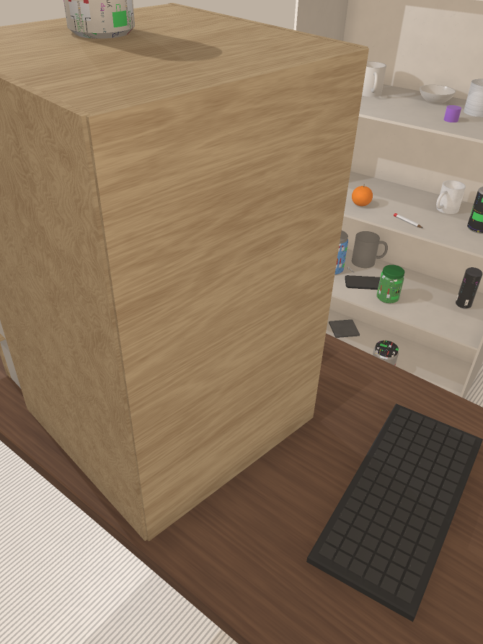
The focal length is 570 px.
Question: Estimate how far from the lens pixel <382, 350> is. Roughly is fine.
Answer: around 205cm

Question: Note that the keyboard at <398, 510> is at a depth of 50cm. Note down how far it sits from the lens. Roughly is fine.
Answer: 50cm

